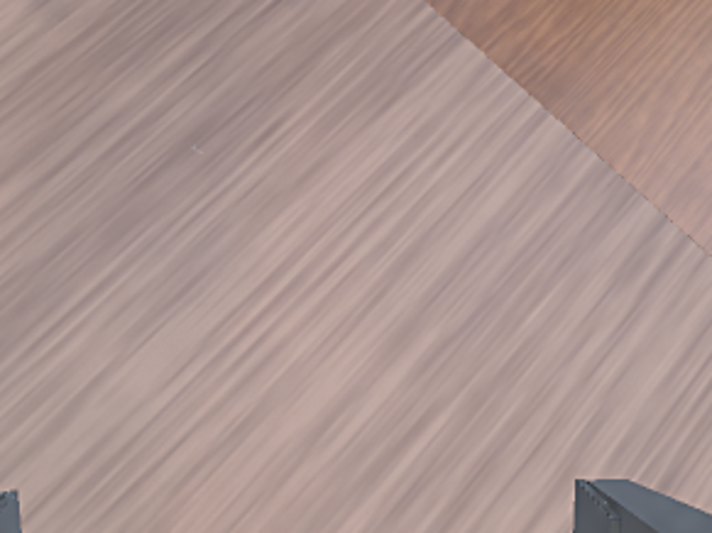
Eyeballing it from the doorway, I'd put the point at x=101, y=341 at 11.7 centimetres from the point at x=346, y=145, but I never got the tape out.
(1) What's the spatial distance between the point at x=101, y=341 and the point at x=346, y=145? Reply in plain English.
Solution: Close to 14.5 centimetres.
